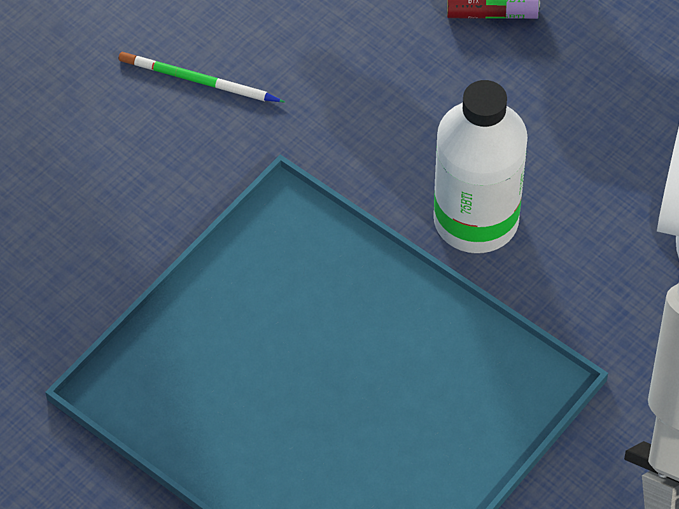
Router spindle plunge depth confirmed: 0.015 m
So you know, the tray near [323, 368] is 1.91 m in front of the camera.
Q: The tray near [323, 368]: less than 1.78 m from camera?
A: No
